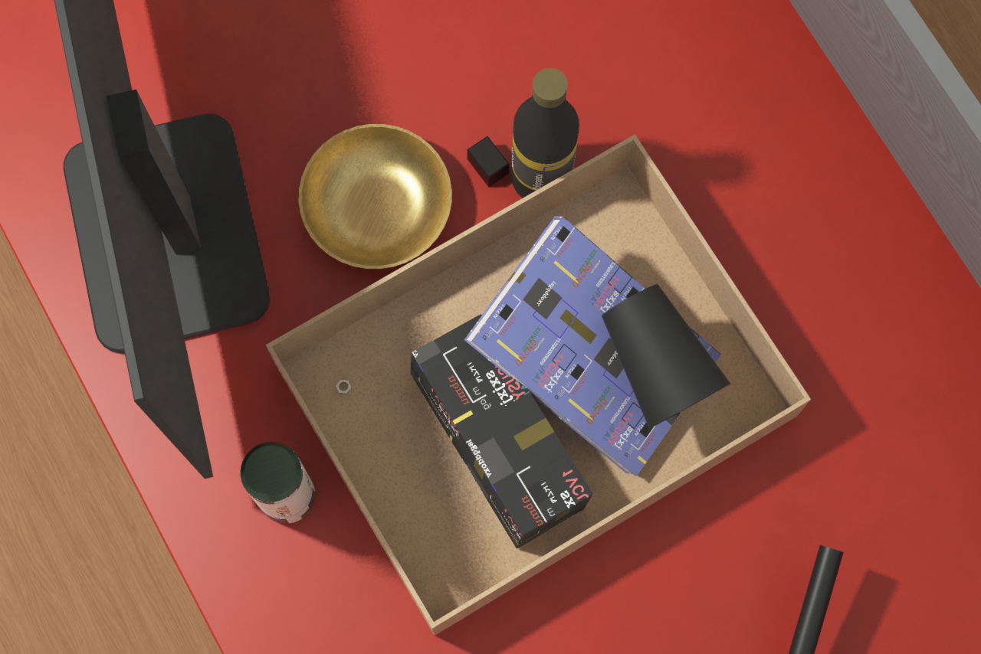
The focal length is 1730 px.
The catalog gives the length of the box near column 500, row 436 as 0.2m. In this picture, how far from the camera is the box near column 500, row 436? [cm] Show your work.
Physical size = 20.0 cm (from the question)
Edges: (442, 335), (557, 525)
Size in pixels = sqrt((557 - 442)**2 + (525 - 335)**2) = 222 px
Depth = focal length * physical size / size in pixels = 1730 * 20.0 / 222 = 155.9 cm
